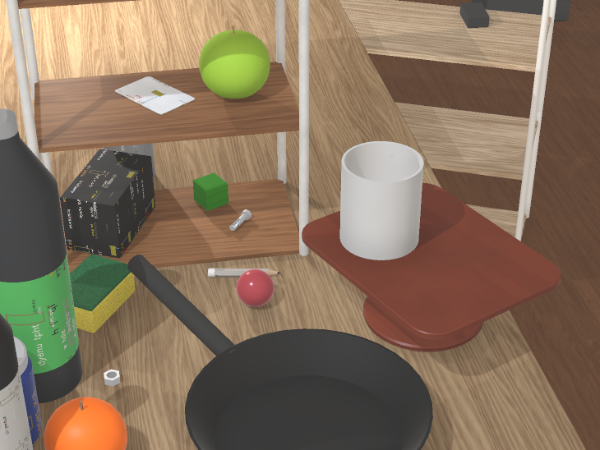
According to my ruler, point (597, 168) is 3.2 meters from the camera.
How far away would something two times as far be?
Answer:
6.4 meters
